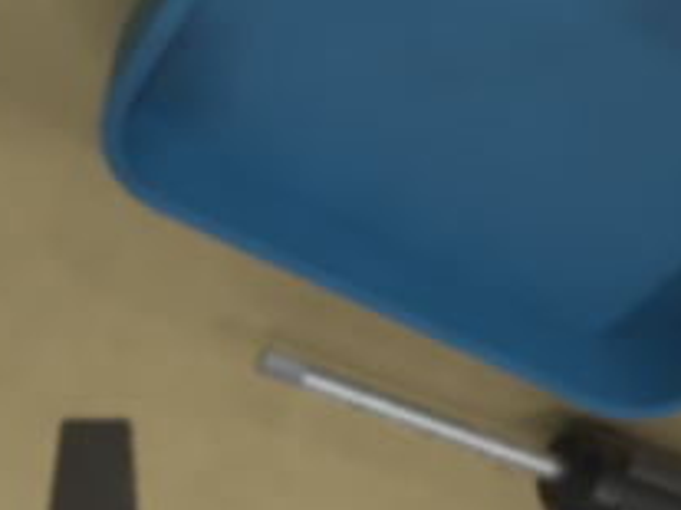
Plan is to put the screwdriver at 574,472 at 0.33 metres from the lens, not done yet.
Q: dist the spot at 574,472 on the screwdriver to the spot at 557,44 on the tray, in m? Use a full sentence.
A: A string stretched from the spot at 574,472 on the screwdriver to the spot at 557,44 on the tray would measure 0.106 metres.
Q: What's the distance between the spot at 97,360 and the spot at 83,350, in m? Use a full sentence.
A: From the spot at 97,360 to the spot at 83,350 it is 0.004 metres.
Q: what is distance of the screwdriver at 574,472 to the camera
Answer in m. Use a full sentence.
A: The z-distance from the camera to the screwdriver at 574,472 is 0.269 metres.
